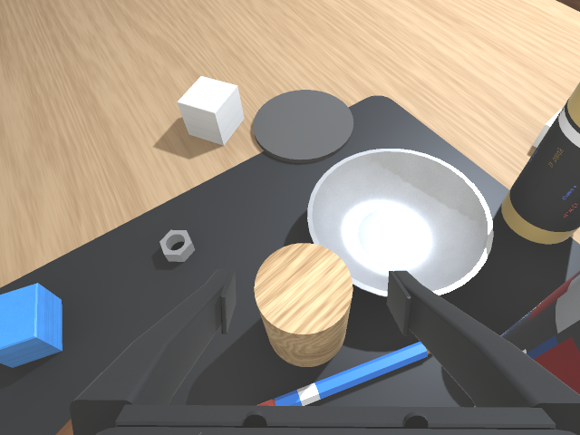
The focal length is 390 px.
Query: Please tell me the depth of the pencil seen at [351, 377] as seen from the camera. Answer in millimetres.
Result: Approximately 213 millimetres.
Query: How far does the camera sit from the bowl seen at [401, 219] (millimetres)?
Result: 273 millimetres or so.
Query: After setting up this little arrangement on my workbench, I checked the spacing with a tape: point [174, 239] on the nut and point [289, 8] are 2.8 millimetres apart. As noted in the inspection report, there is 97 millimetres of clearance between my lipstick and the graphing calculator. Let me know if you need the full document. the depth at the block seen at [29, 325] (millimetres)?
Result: Approximately 220 millimetres.
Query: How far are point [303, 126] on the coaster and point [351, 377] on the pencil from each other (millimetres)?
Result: Just about 202 millimetres.
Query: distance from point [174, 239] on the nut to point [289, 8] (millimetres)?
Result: Roughly 314 millimetres. The 2.8 millimetres figure must have the wrong number or unit.
